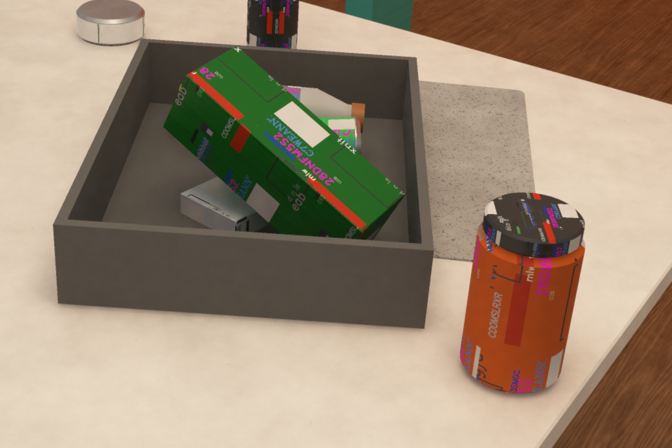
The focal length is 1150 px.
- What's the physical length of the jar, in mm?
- roughly 151 millimetres
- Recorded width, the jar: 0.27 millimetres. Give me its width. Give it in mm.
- About 77 millimetres, going by the photo. Is 0.27 millimetres a typo?
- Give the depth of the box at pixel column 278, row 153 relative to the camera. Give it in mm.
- roughly 963 millimetres
